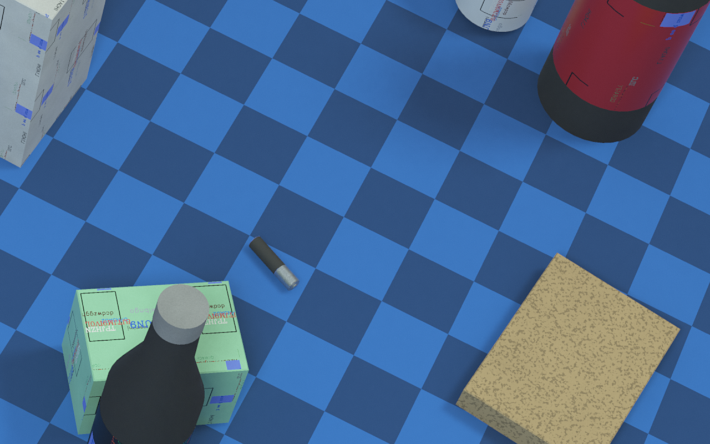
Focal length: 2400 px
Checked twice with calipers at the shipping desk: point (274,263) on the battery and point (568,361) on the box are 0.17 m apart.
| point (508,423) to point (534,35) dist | 0.29 m. |
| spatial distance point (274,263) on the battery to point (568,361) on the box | 0.17 m. |
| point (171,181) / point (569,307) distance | 0.23 m. |
